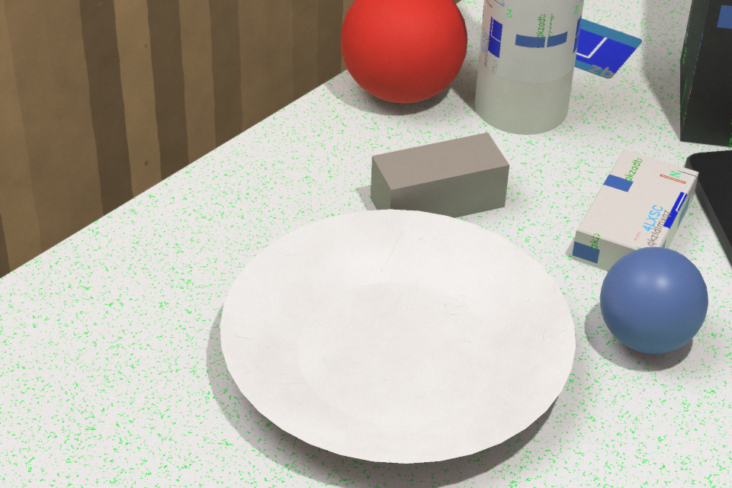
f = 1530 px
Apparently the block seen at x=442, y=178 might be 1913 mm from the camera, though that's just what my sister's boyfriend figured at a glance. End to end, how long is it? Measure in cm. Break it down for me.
Depth ≈ 89.6 cm
Endpoints: (371, 195), (509, 167)
Apparent span = sqrt((509 - 371)^2 + (195 - 167)^2) = 141 px
Physical span = depth * apparent span / focal length = 89.6 * 141 / 1530 = 8.3 cm
